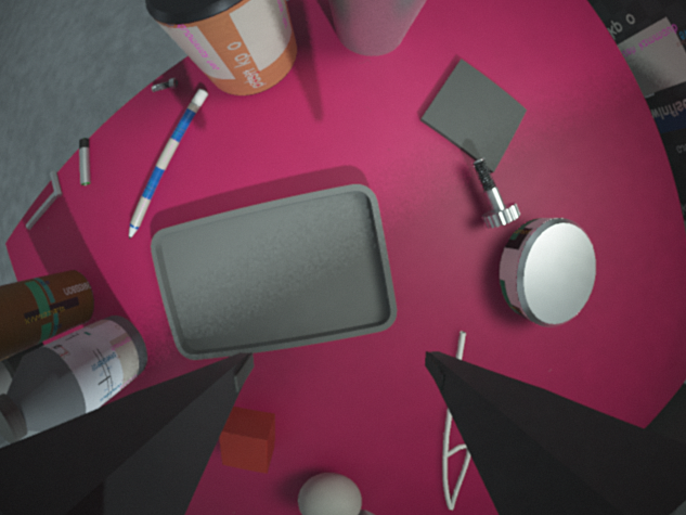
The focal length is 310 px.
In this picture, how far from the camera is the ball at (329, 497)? 20.4 cm
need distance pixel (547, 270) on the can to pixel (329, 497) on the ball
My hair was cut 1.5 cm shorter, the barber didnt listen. 24.6 cm
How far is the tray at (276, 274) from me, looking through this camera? 22.5 cm
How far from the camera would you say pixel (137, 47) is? 77.9 cm
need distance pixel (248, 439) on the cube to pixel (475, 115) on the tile 30.3 cm
